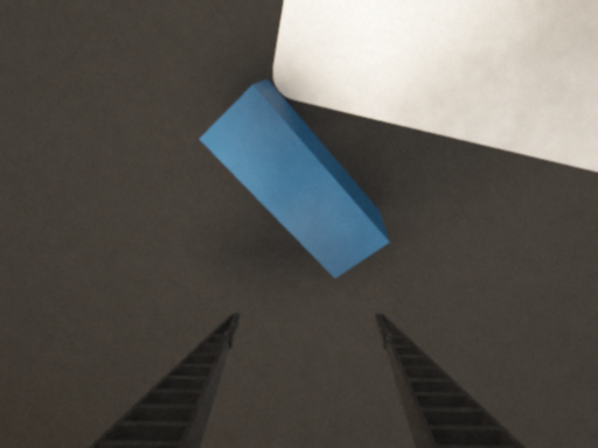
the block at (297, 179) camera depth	210 millimeters
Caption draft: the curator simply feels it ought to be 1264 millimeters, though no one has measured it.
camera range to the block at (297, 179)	210 millimeters
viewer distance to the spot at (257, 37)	223 millimeters
